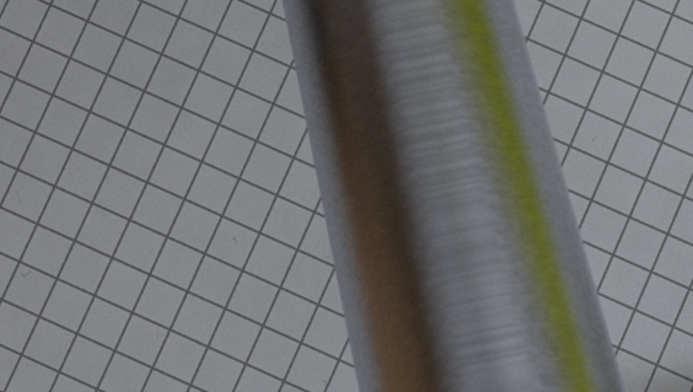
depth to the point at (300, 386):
19.1 in
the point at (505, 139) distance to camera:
11.5 in
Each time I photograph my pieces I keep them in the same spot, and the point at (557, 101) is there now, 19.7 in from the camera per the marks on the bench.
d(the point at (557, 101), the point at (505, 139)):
8.1 in
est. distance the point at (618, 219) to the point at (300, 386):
3.8 in
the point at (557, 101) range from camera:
19.7 in
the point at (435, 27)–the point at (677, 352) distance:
8.4 in
